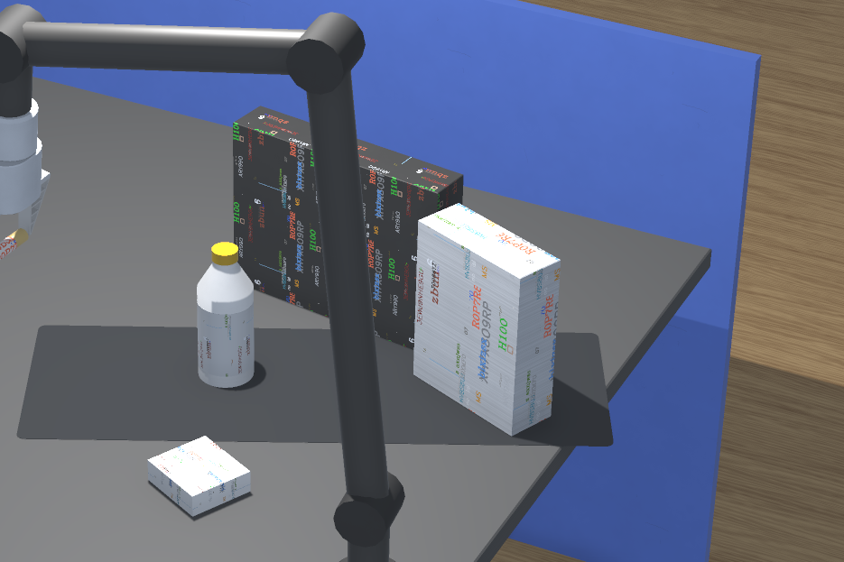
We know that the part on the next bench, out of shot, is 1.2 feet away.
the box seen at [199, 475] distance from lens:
9.1 feet
